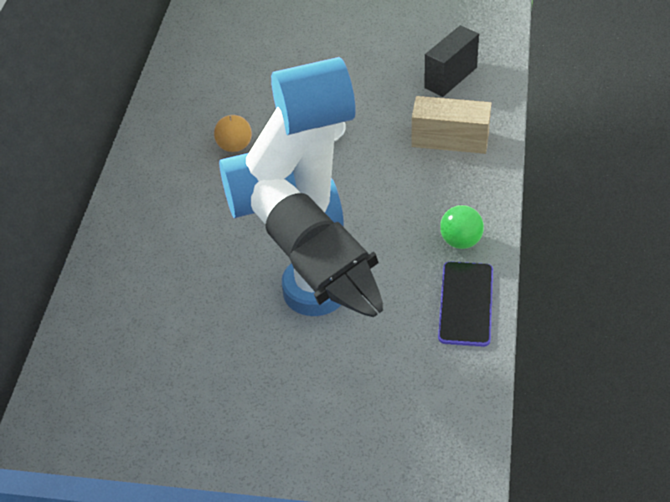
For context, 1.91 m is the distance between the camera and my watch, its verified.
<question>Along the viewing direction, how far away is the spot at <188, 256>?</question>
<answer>about 1.78 m</answer>
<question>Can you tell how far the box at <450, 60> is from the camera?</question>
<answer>about 1.96 m</answer>
